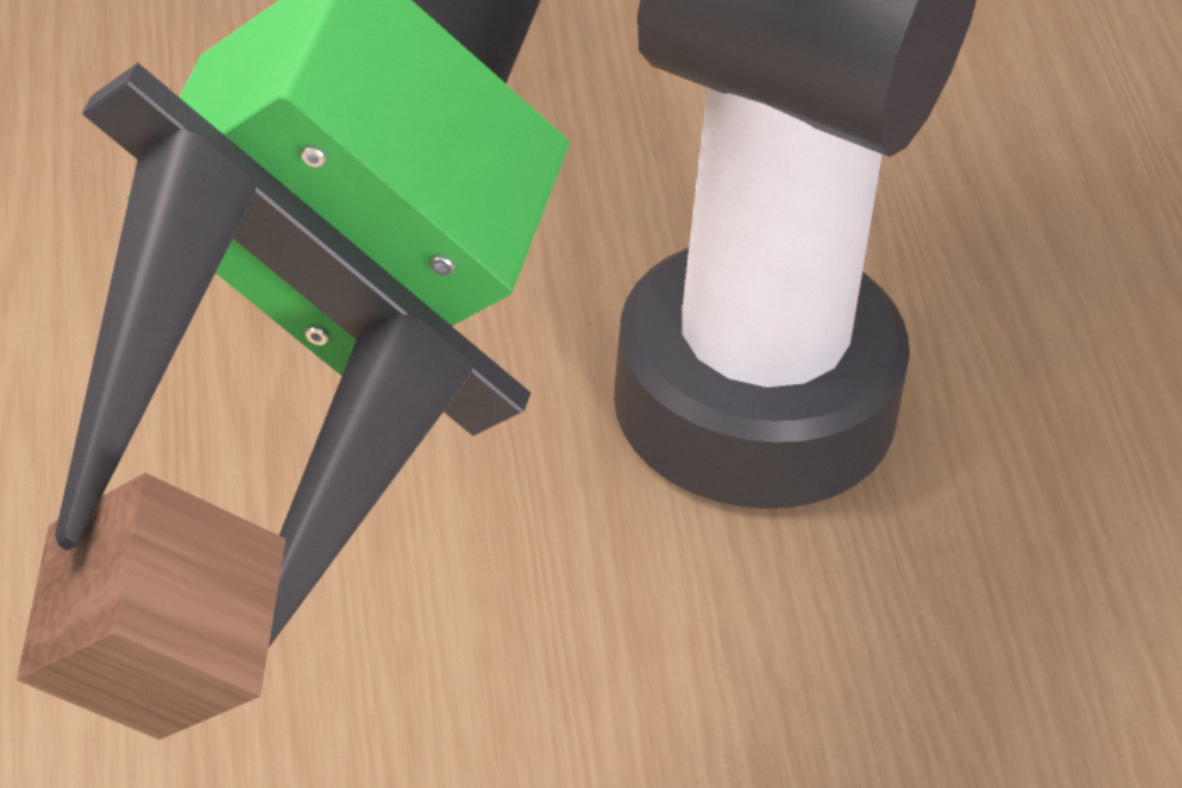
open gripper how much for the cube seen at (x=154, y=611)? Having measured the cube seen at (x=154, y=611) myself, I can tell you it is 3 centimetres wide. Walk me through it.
Real span ~ 3.0 cm, as given
No estimate is needed, so the answer is 3.0 cm.
